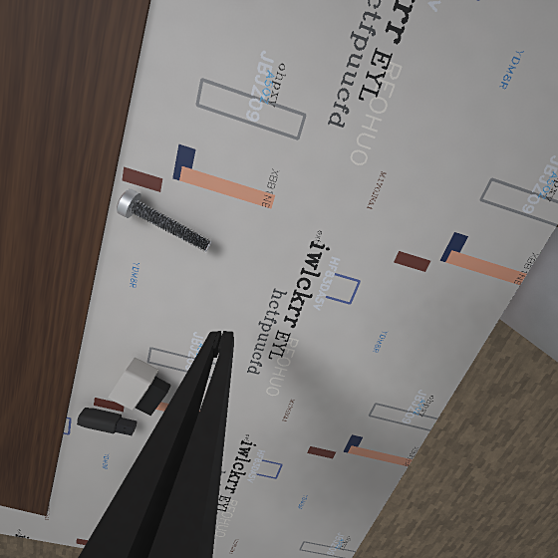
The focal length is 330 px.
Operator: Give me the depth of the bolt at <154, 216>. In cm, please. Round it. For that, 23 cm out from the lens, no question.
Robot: 23
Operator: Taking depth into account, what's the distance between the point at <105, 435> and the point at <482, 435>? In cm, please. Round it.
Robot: 227
